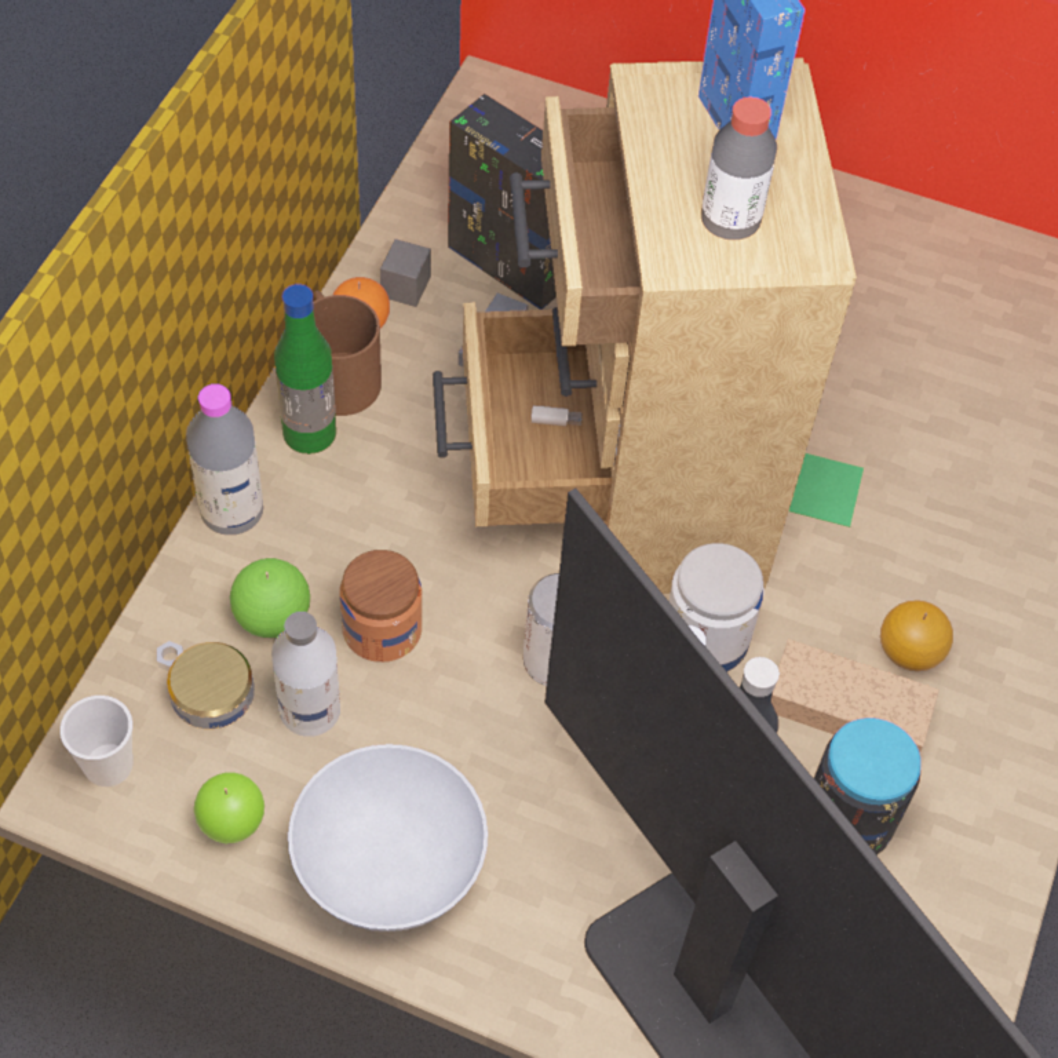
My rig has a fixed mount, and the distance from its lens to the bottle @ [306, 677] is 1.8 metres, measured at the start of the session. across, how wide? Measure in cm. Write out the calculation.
Depth ≈ 180.0 cm, as given
Opposite edges: (275, 677), (336, 671)
Size in the image = sqrt((336 - 275)^2 + (677 - 671)^2) = 61 px
Focal length ≈ 1870 px
Physical size = depth * size in the image / focal length = 180.0 * 61 / 1870 = 5.9 cm
